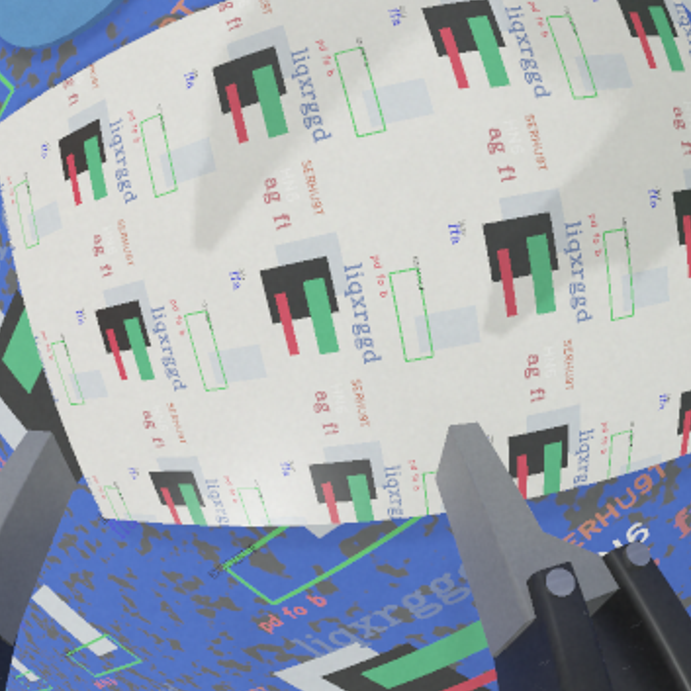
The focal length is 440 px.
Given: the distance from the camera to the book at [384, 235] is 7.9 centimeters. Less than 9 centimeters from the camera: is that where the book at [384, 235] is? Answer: Yep
